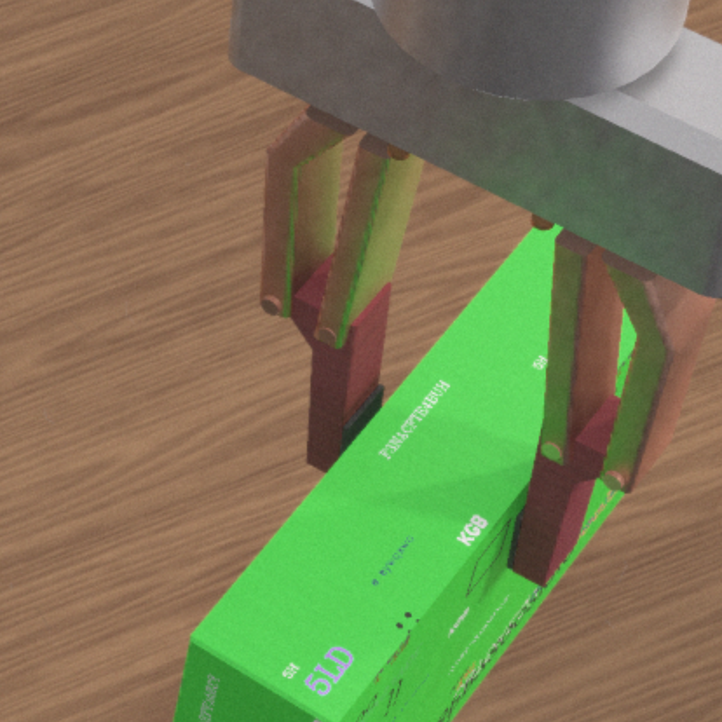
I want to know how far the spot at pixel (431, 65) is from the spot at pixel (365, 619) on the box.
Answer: Approx. 136 mm.
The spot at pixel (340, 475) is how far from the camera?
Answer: Approx. 787 mm.
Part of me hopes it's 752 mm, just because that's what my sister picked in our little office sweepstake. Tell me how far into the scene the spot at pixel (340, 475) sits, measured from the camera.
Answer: Approx. 787 mm.
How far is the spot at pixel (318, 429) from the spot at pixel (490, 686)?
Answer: Approx. 1271 mm.
